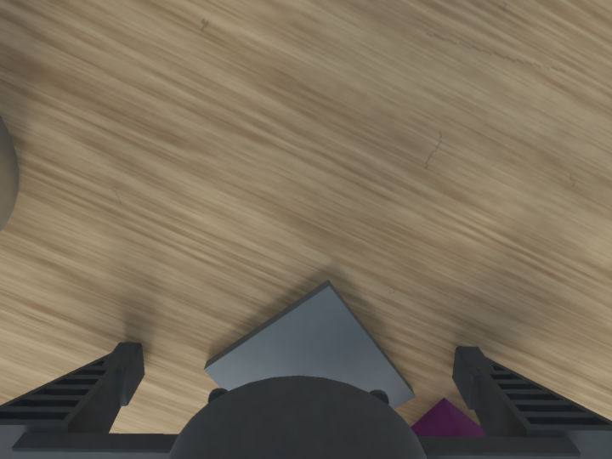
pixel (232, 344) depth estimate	0.158m
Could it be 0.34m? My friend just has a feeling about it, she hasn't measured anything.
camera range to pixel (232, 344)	0.158m
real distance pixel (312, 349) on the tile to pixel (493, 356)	0.062m
